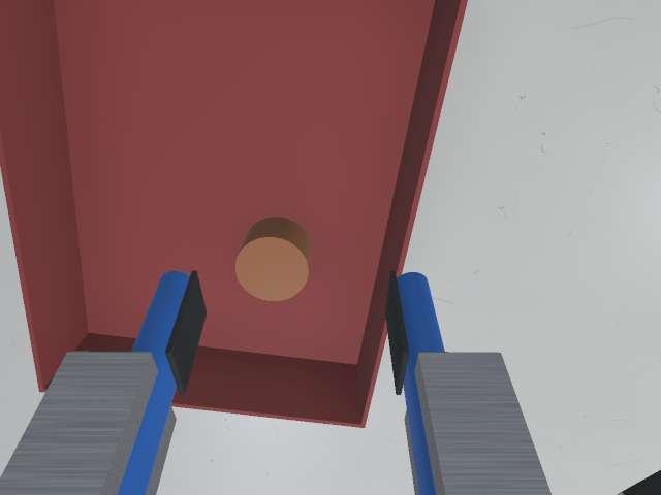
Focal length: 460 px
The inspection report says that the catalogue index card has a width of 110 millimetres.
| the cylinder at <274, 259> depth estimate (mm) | 238 |
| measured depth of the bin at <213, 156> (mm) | 242 |
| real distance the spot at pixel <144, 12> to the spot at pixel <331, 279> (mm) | 166 |
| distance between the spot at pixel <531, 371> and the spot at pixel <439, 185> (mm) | 149 |
